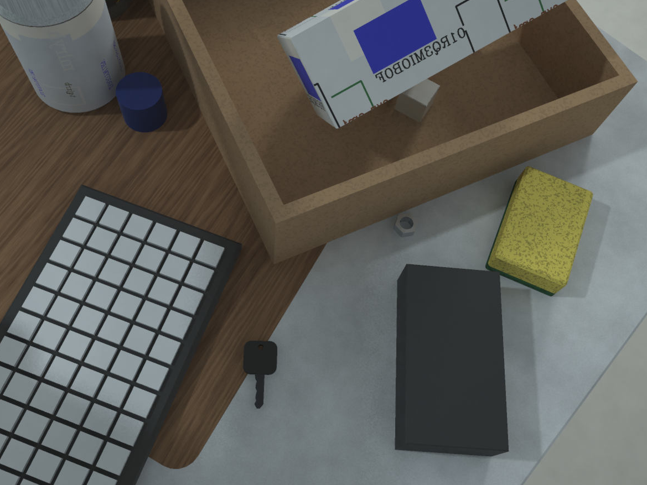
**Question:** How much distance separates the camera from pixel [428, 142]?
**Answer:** 55.3 cm

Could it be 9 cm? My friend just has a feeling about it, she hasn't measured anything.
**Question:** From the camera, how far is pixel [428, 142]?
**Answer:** 55.3 cm

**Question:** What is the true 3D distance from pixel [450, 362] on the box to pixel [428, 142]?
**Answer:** 19.5 cm

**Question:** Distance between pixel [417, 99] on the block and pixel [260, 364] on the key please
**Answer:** 24.5 cm

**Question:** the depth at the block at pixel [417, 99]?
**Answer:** 53.9 cm

